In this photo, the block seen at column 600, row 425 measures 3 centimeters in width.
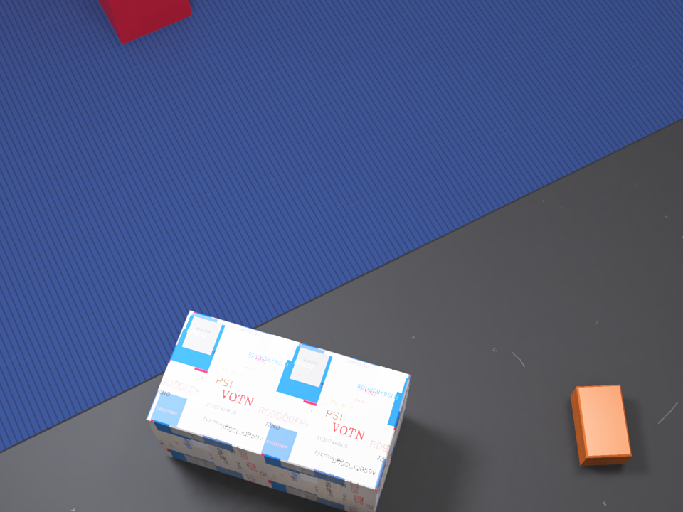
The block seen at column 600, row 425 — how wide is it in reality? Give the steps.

Real size = 3.0 cm (from the question)
There's nothing to calculate: the width is 3.0 cm.
